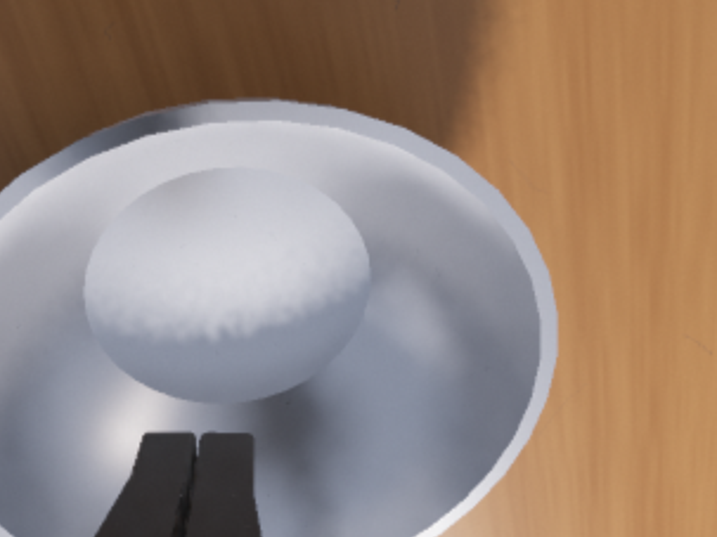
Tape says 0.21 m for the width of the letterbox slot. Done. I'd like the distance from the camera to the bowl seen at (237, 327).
0.184 m.
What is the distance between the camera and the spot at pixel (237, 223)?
0.17 m.
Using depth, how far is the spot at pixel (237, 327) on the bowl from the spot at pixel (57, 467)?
0.046 m.
